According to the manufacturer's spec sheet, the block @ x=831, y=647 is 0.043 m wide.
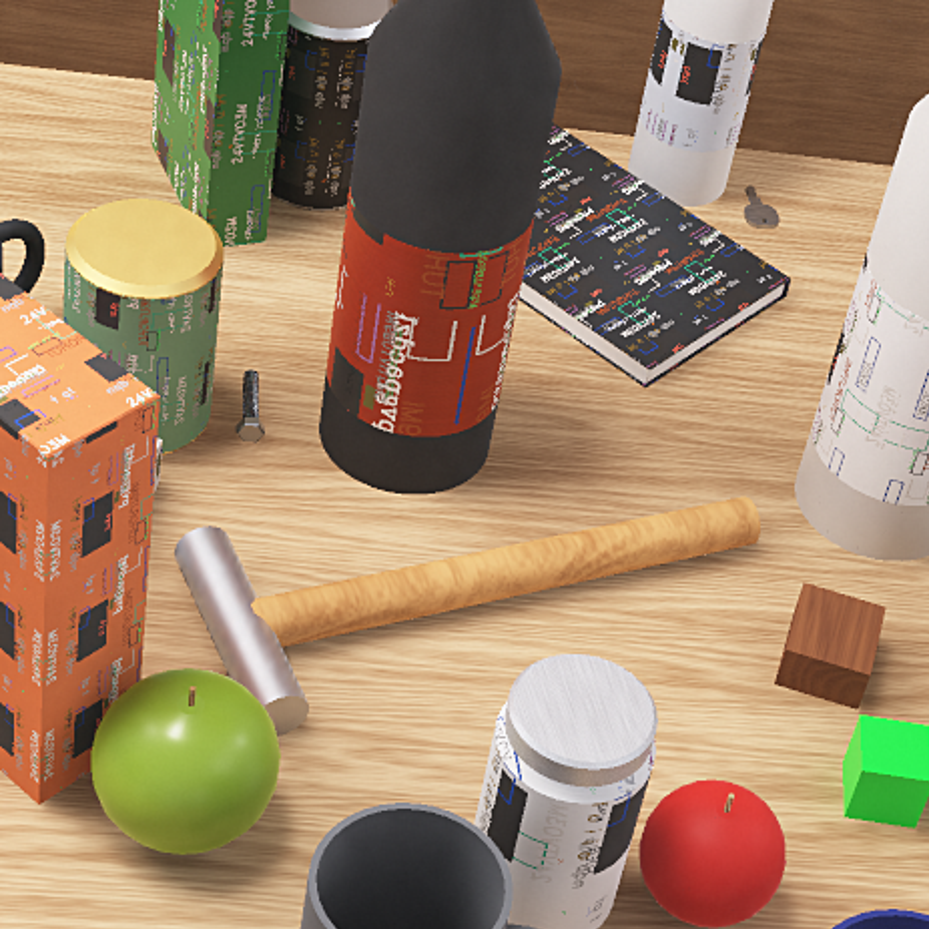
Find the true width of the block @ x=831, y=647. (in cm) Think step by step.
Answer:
True span = 4.3 cm (from the question)
No estimate is needed, so the answer is 4.3 cm.
